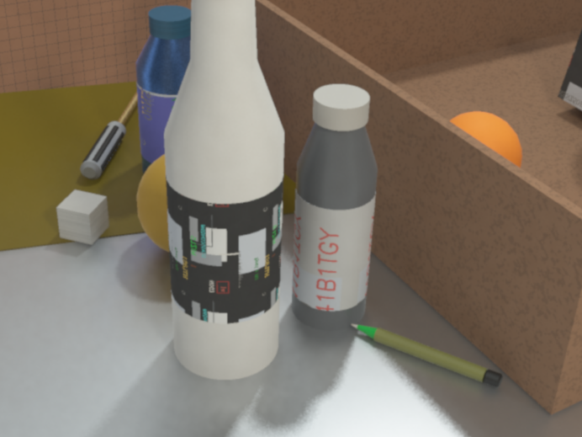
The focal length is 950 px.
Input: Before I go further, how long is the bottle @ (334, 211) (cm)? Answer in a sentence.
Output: The true length of the bottle @ (334, 211), not its pixel size, is 14.8 cm.
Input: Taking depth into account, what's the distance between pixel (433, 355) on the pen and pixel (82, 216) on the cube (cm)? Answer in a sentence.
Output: The direct distance between pixel (433, 355) on the pen and pixel (82, 216) on the cube works out to 24.3 cm.
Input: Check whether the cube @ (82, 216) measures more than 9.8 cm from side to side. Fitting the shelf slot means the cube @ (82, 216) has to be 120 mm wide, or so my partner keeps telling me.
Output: no
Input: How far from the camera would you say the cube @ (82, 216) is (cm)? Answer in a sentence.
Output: The z-distance from the camera to the cube @ (82, 216) is 61.6 cm.
